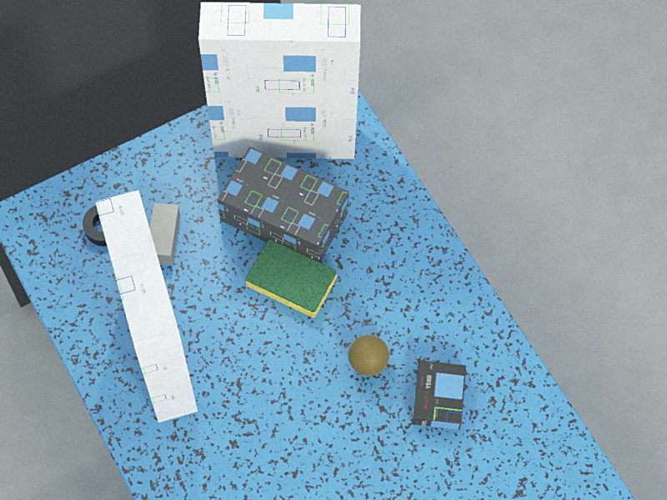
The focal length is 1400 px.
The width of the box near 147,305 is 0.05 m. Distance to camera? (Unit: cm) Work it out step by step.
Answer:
Physical size = 5.0 cm (given)
Edges: (125, 312), (169, 300)
Apparent size = sqrt((169 - 125)^2 + (312 - 300)^2) = 46 px
Distance = focal length * physical size / apparent size = 1400 * 5.0 / 46 = 152.2 cm
